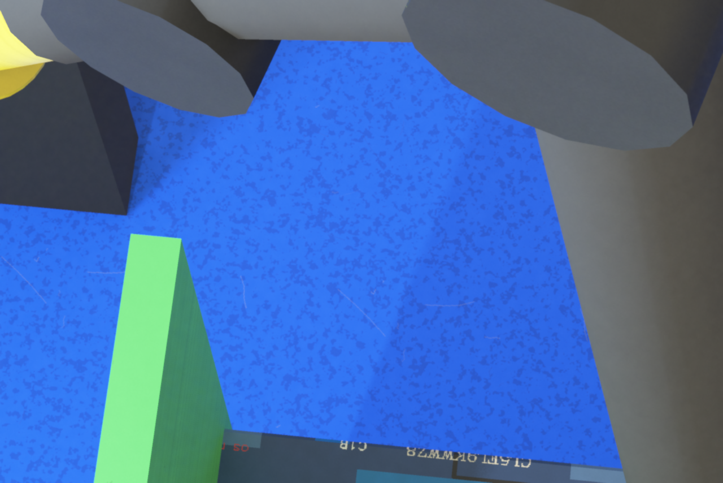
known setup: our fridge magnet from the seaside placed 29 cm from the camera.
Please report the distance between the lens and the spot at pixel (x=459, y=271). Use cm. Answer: 191.4 cm
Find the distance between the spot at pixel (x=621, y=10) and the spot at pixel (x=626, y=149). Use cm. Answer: 5.8 cm
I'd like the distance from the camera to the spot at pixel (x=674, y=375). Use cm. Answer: 70.3 cm
